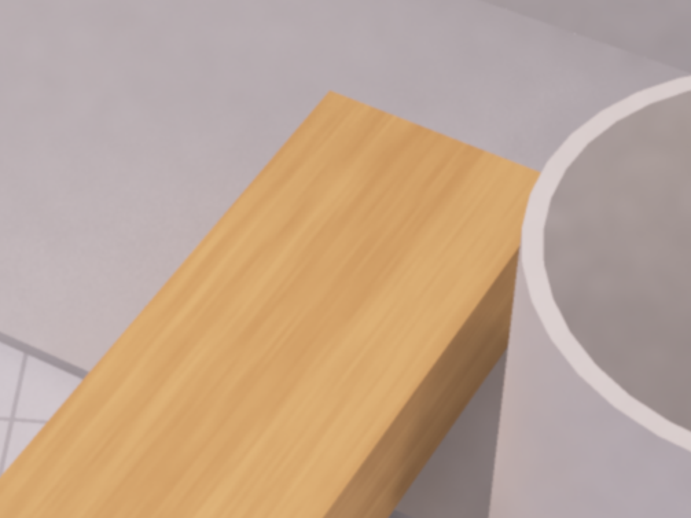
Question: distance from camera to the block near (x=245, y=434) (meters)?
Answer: 0.411 m

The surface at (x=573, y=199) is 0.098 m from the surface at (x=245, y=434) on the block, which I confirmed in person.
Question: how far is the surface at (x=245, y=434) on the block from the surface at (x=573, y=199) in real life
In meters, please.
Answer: 0.098 m

